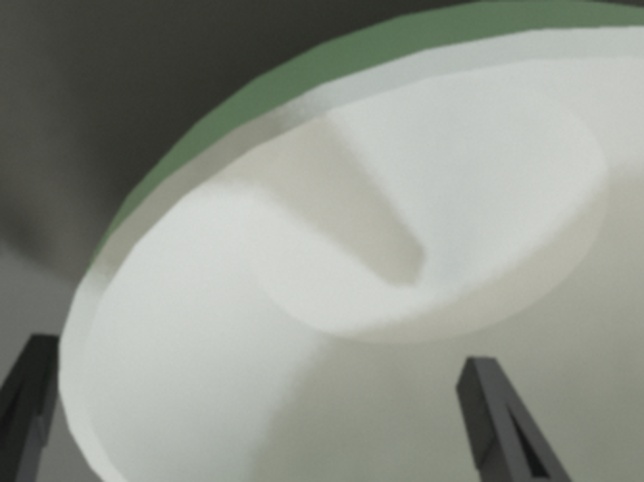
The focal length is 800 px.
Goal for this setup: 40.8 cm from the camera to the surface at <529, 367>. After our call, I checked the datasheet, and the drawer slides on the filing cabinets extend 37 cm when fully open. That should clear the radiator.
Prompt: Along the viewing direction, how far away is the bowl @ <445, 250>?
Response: 13.9 cm.

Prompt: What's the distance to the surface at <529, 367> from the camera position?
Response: 15.4 cm.

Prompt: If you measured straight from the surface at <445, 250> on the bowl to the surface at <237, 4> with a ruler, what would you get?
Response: 5.6 cm.

